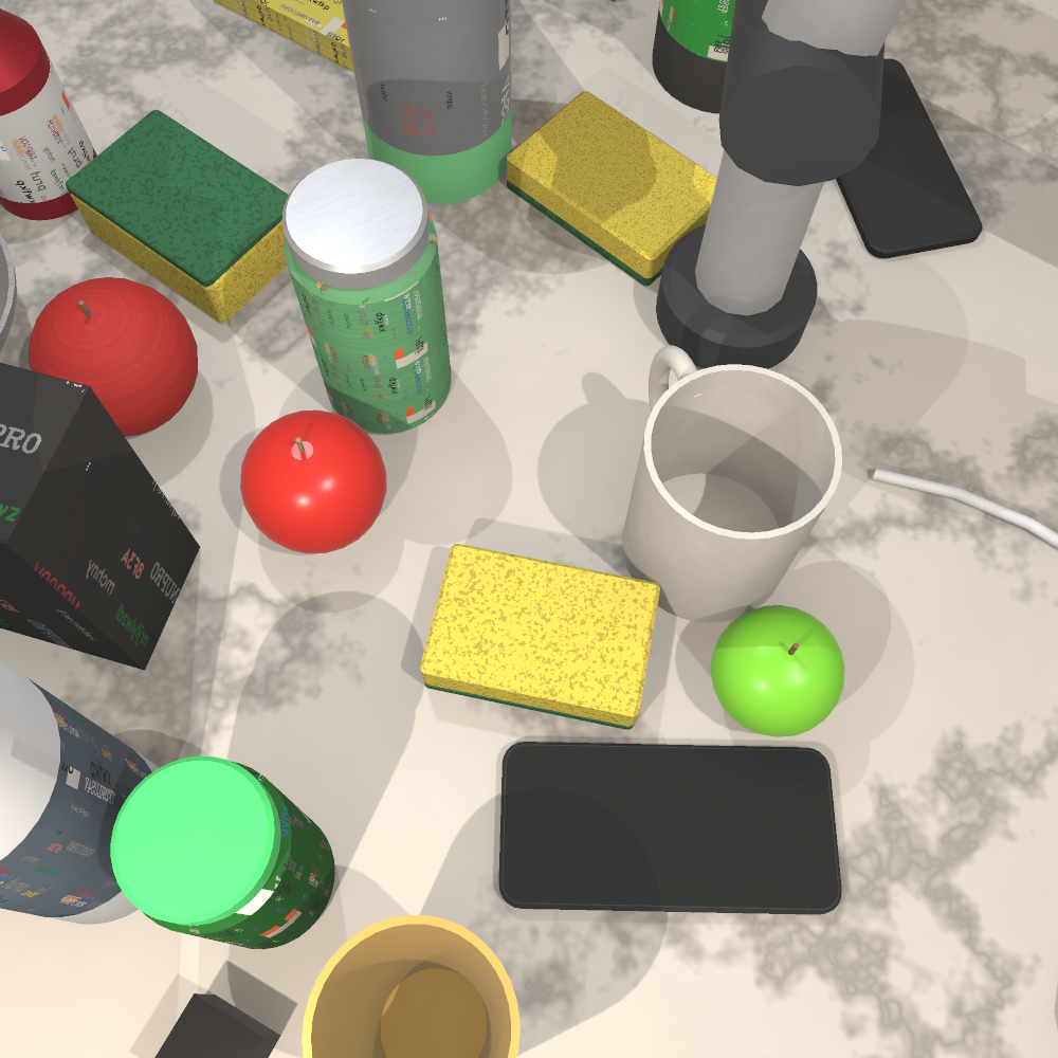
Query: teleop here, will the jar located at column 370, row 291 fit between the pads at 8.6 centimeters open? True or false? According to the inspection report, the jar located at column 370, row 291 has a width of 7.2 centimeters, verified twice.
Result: true
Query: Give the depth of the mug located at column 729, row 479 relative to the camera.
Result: 62.4 centimeters
